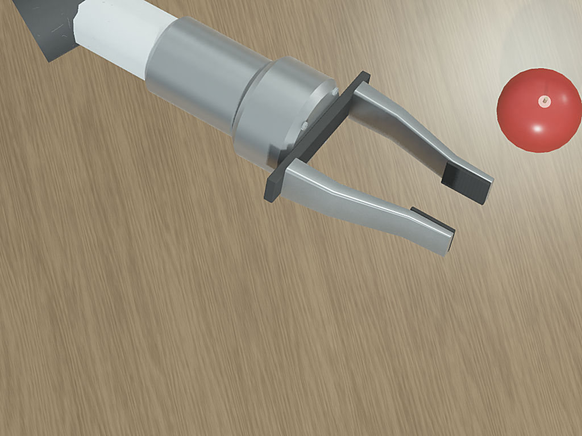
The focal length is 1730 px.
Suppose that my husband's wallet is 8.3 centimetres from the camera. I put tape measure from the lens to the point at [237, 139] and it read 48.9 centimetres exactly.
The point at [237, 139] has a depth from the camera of 48.9 centimetres.
